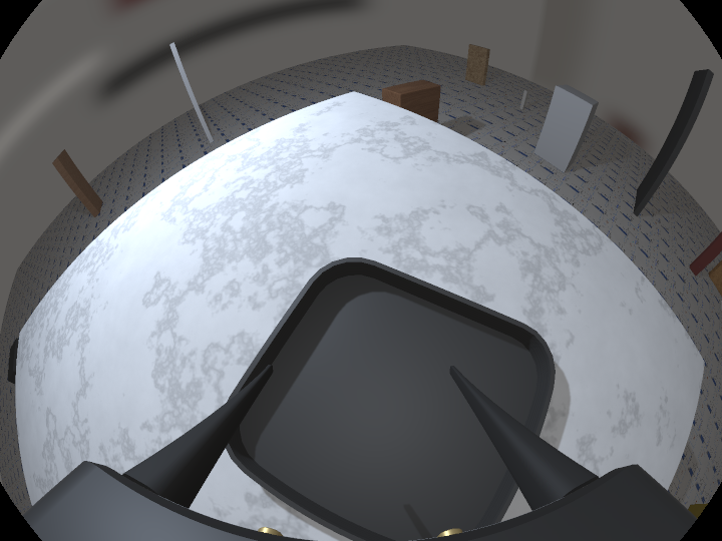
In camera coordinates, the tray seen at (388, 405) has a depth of 20 centimetres.
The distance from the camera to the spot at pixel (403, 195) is 34 centimetres.
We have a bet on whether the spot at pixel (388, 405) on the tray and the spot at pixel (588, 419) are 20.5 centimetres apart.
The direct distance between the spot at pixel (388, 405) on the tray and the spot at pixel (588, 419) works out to 21.5 centimetres.
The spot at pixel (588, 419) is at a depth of 16.1 centimetres.
